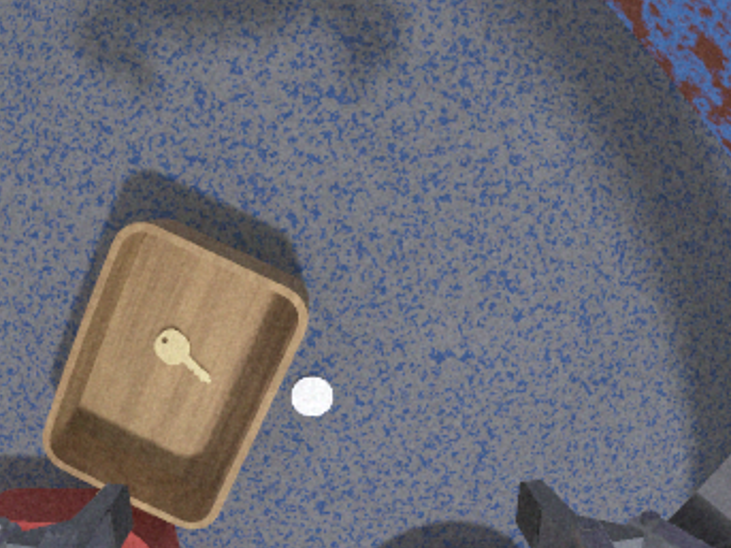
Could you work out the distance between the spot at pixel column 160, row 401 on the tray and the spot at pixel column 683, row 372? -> ~0.34 meters
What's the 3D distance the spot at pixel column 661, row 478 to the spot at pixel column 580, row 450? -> ~0.074 meters
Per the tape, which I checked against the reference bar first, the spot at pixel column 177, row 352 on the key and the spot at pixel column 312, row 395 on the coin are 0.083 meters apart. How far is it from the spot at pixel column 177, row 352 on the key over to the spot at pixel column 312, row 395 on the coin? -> 0.083 meters
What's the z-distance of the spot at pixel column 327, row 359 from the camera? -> ~0.369 meters
